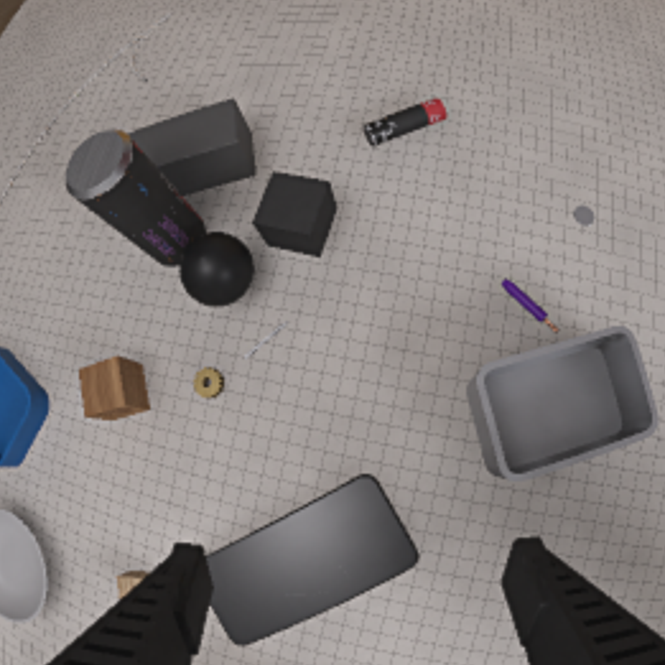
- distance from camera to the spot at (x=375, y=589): 31.1 cm
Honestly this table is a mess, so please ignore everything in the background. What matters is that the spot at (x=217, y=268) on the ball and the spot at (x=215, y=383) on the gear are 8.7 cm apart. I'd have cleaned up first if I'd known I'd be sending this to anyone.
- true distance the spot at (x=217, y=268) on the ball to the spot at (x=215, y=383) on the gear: 8.7 cm
